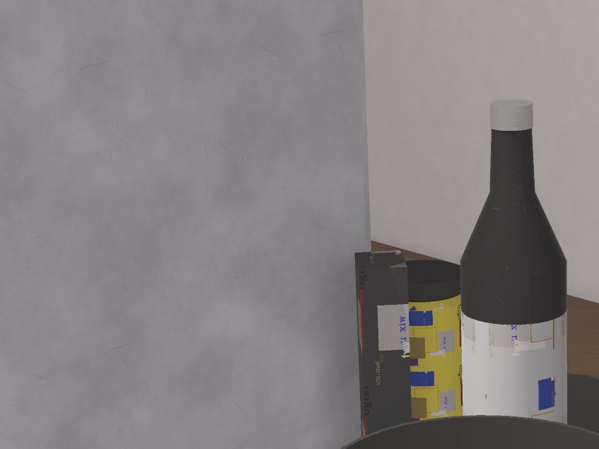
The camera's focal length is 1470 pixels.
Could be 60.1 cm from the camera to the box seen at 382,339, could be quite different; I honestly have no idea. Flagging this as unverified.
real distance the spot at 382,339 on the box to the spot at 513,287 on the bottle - 11.8 cm.
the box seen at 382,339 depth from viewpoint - 109.5 cm.
